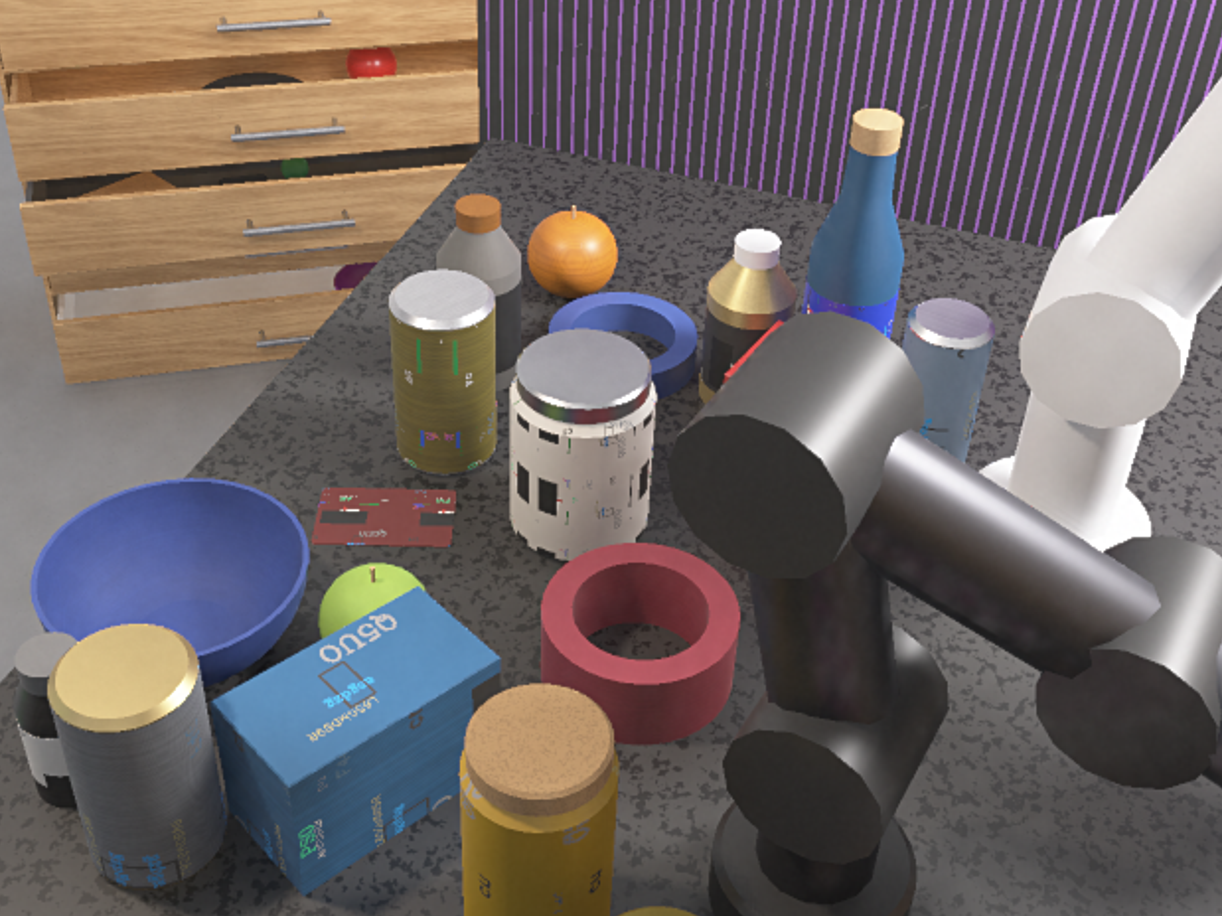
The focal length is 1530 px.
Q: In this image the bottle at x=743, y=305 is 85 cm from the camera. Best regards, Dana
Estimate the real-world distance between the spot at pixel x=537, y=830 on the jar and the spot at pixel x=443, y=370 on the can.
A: 31.3 cm
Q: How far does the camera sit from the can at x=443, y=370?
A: 79.3 cm
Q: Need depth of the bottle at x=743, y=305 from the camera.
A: 85 cm
